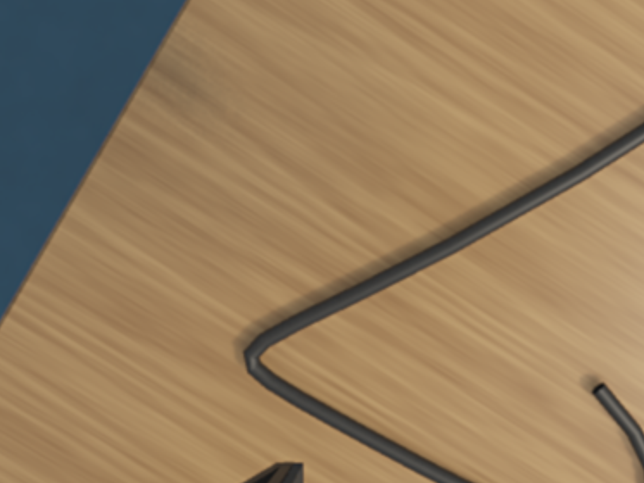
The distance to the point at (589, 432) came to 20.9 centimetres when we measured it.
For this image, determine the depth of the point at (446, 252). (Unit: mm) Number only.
204
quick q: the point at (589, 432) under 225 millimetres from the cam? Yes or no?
Yes.
